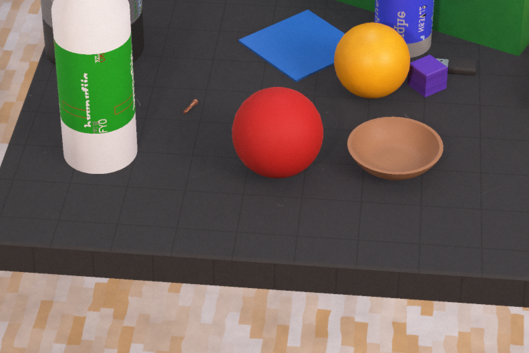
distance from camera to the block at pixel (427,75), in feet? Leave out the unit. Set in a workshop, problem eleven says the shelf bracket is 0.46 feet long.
4.6
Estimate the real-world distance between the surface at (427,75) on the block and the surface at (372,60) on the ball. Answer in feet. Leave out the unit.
0.2
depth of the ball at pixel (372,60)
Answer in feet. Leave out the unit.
4.5
